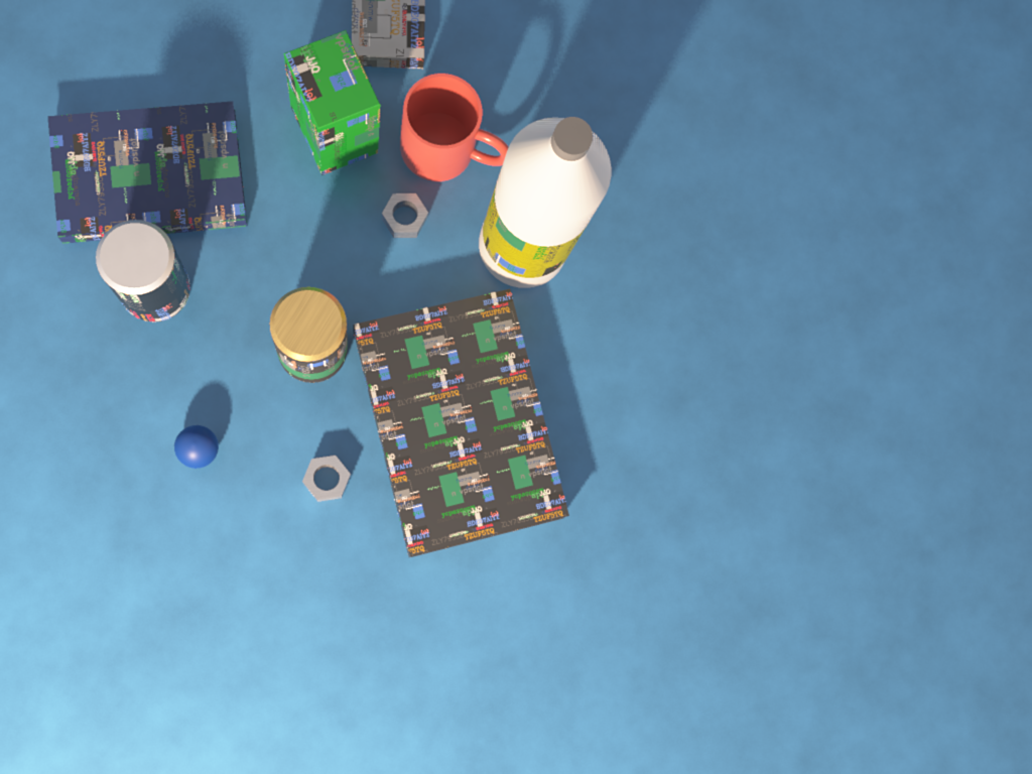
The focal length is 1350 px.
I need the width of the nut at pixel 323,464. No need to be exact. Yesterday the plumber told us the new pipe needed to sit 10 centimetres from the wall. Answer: The nut at pixel 323,464 measures 4 centimetres across.
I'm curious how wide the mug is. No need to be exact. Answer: The mug measures 8 centimetres across.
